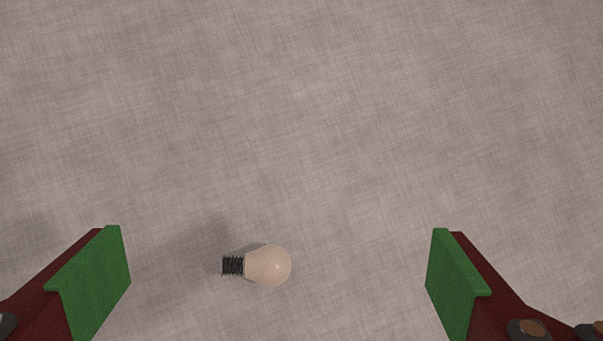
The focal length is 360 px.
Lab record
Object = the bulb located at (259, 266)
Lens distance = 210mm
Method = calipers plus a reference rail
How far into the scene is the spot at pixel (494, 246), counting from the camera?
Depth: 259mm.

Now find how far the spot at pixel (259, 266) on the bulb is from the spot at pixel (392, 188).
I get 106mm.

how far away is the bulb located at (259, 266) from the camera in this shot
It's 210mm.

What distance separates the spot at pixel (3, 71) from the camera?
The depth is 222mm.

